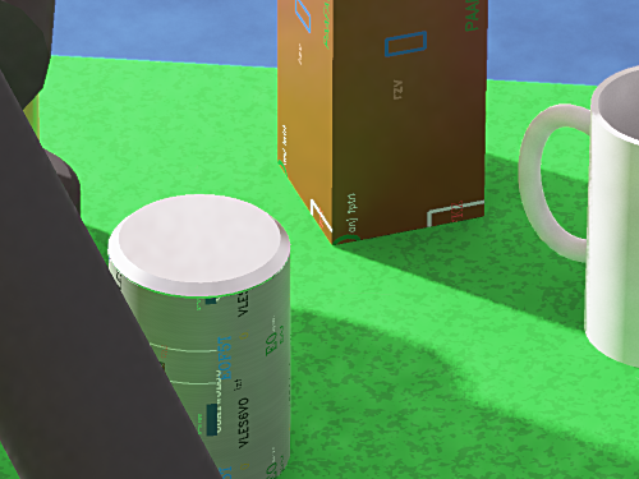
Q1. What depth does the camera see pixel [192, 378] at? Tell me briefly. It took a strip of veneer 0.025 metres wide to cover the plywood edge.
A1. About 2.6 metres from the camera.

